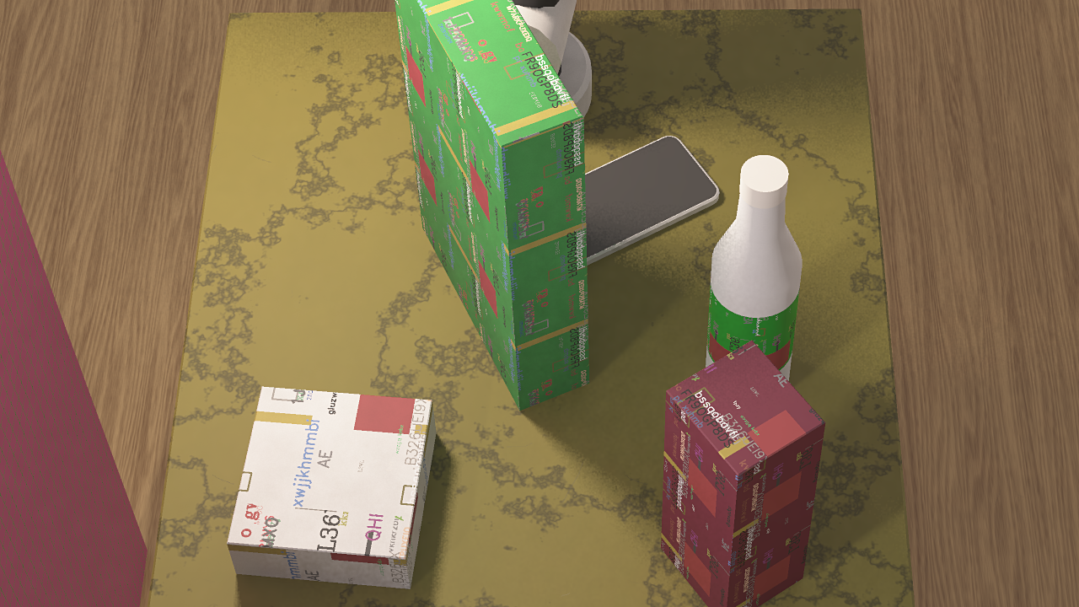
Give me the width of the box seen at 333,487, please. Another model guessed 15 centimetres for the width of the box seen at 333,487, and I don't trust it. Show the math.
Distance from the camera ≈ 146.5 cm
Opposite edges: (241, 478), (425, 495)
Span in pixels = √((425 − 241)² + (495 − 478)²) = 185 px
Focal length ≈ 2160 px
Physical span = distance from the camera × span in pixels / focal length = 146.5 × 185 / 2160 = 12.5 cm
